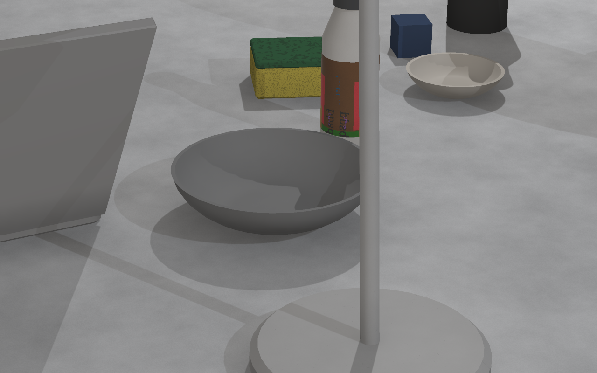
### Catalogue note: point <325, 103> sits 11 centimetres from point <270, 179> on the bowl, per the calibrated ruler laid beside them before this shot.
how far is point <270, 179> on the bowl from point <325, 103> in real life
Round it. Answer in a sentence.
In the real scene, point <270, 179> on the bowl and point <325, 103> are separated by 11 centimetres, point to point.

